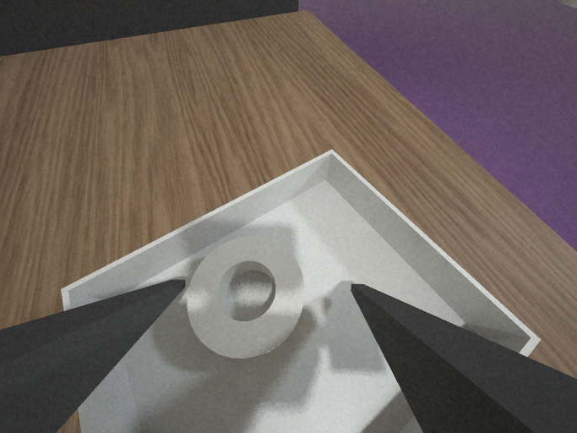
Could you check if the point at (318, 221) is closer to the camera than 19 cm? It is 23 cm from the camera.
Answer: No
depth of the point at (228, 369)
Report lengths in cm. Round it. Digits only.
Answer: 17
